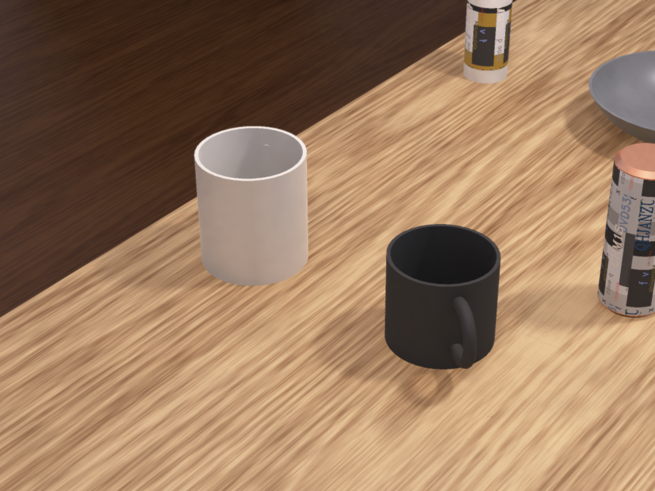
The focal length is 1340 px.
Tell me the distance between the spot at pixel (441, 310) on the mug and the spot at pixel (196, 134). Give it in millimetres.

Around 2134 mm

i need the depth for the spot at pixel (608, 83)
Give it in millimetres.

Around 1370 mm

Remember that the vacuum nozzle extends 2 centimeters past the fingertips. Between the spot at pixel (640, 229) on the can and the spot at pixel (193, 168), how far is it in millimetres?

Around 1991 mm

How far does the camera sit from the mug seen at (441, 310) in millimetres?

Around 992 mm

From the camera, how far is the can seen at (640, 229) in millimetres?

Around 1026 mm

